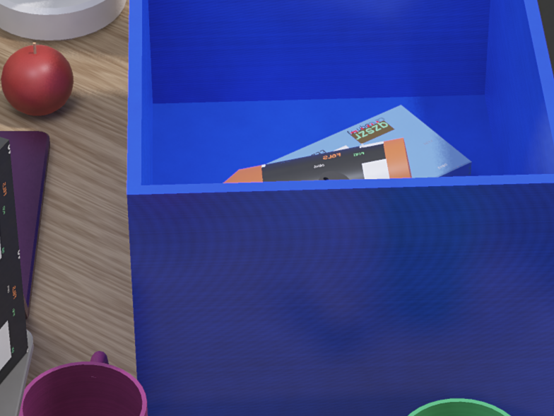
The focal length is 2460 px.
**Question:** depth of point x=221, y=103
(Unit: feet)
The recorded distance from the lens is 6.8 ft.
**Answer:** 6.8 ft

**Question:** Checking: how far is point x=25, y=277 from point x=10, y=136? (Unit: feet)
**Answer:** roughly 0.6 ft

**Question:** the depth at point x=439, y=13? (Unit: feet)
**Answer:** roughly 6.6 ft

